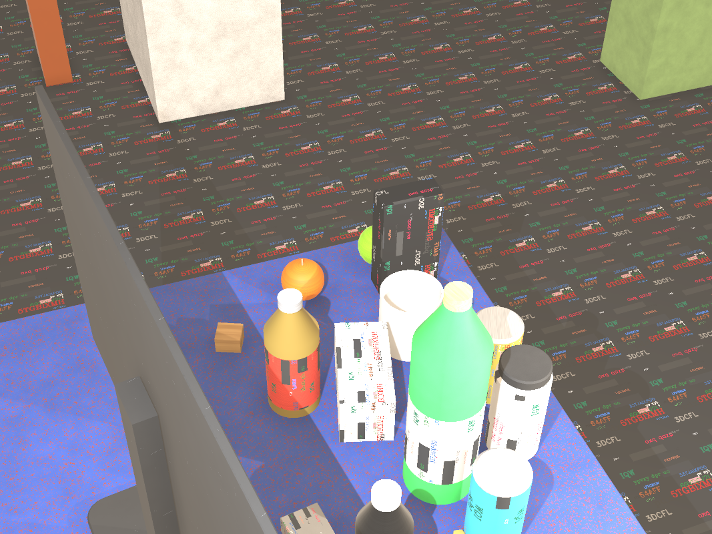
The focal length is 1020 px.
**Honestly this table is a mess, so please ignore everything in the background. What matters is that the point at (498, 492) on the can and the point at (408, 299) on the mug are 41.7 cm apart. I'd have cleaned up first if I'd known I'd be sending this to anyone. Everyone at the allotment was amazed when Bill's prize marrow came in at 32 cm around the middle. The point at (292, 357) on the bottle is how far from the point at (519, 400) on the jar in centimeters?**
29

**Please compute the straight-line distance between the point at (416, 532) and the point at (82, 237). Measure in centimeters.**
53.2

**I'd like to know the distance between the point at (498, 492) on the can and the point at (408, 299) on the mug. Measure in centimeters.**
41.7

